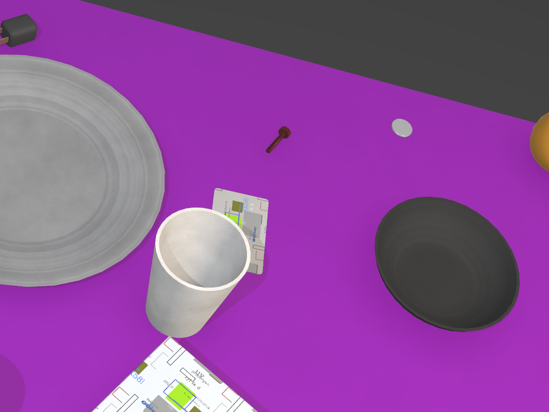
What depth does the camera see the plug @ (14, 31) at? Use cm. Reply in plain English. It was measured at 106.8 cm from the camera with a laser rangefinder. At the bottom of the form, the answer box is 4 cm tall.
The plug @ (14, 31) sits 106.8 cm from the camera.
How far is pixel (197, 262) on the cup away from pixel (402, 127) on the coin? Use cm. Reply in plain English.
Taking depth into account, pixel (197, 262) on the cup and pixel (402, 127) on the coin are 31.2 cm apart.
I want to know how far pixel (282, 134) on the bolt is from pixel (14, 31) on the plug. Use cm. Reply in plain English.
A straight line from pixel (282, 134) on the bolt to pixel (14, 31) on the plug would be 27.4 cm long.
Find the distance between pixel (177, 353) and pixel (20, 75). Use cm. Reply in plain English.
As the crow flies, pixel (177, 353) to pixel (20, 75) is 33 cm.
